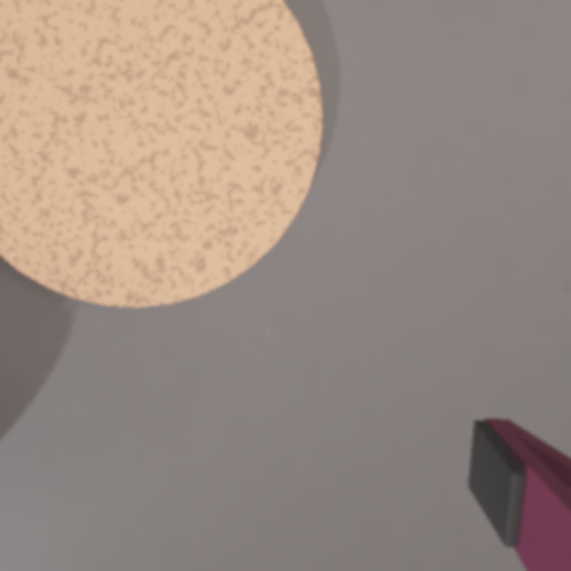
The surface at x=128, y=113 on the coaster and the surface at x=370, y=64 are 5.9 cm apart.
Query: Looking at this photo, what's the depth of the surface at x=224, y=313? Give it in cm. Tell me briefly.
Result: The camera is 17.7 cm from the surface at x=224, y=313.
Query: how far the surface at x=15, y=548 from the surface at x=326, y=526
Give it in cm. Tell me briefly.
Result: I get 9 cm.
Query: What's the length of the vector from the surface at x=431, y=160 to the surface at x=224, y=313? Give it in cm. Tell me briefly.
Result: 6.5 cm
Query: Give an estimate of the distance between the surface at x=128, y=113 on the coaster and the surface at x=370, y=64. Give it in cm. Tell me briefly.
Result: From what you told me, 5.9 cm.
